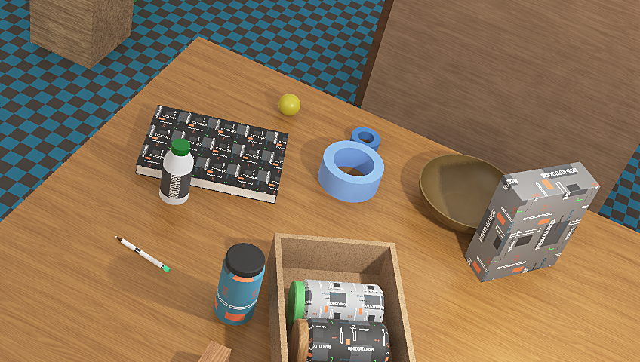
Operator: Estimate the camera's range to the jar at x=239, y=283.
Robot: 1.34 m.
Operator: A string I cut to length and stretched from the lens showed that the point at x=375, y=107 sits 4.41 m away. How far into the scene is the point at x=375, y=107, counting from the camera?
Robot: 4.41 m.
